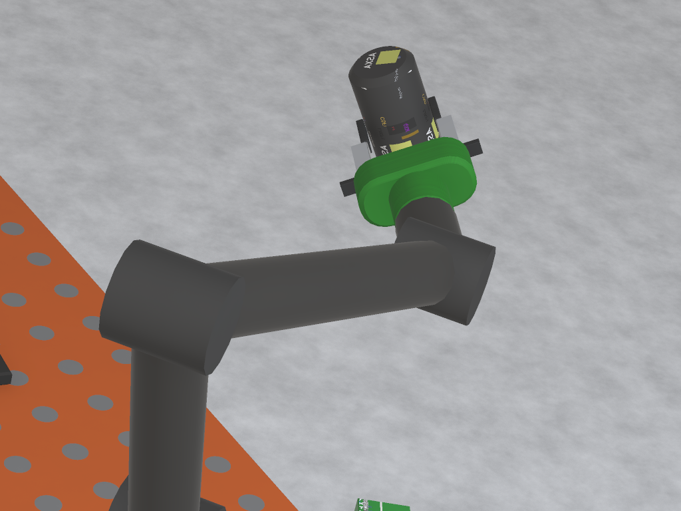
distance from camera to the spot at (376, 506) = 1.77 m
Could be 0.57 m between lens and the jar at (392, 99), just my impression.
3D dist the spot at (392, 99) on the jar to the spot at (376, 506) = 0.45 m
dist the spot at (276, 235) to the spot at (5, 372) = 1.82 m
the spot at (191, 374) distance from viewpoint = 1.57 m
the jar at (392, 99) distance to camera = 2.09 m
